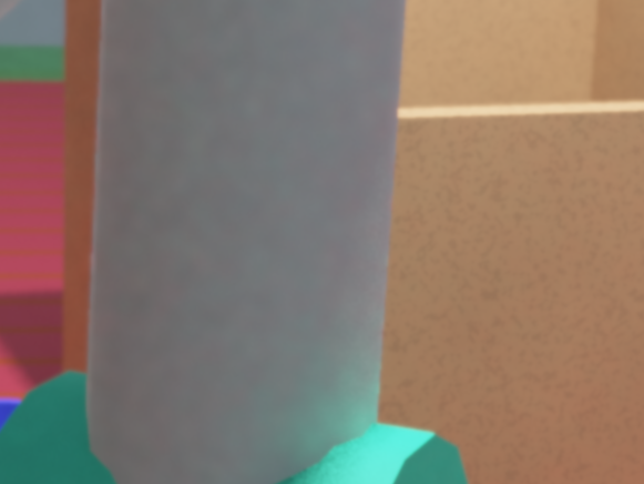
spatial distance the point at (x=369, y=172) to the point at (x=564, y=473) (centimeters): 20.6
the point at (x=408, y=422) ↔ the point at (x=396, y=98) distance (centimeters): 16.1
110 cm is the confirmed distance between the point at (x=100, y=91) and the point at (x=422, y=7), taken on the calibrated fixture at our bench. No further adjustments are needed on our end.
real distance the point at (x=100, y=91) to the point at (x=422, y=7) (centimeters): 110
